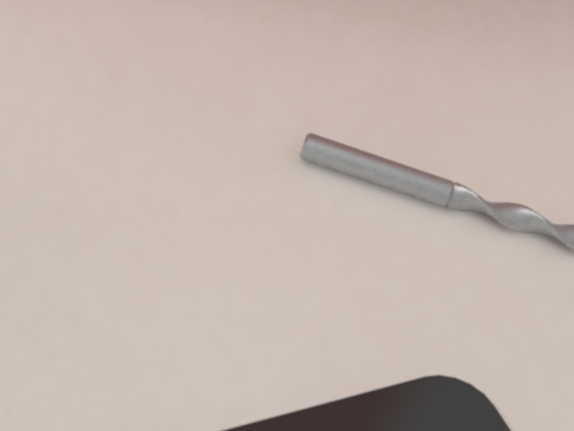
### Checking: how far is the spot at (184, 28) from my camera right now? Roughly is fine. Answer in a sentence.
The spot at (184, 28) sits 30 cm from the camera.

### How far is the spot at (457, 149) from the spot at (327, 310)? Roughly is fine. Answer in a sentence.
Going straight from the spot at (457, 149) to the spot at (327, 310) covers 6 cm.

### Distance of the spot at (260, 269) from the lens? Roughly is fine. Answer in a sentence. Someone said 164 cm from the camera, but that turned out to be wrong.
The camera sees the spot at (260, 269) at a depth of 26 cm.

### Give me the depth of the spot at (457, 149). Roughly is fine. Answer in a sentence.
Measured from the camera, the spot at (457, 149) is 29 cm away.

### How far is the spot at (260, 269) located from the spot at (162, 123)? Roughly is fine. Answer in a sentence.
Between the spot at (260, 269) and the spot at (162, 123), the distance is 4 cm.

